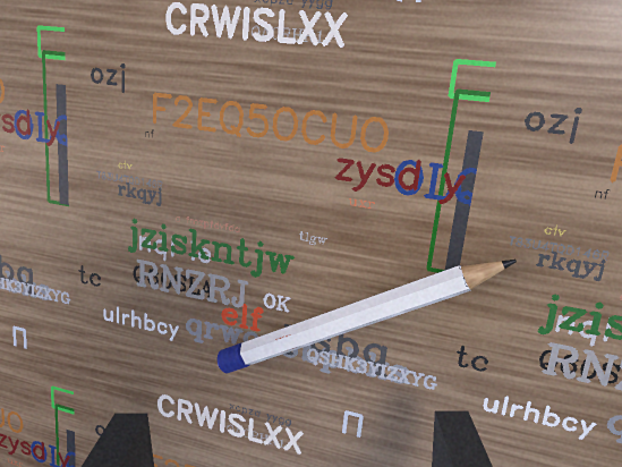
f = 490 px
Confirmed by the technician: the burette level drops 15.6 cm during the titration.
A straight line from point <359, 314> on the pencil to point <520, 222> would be 6.1 cm long.
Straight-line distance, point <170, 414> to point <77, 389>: 4.7 cm.
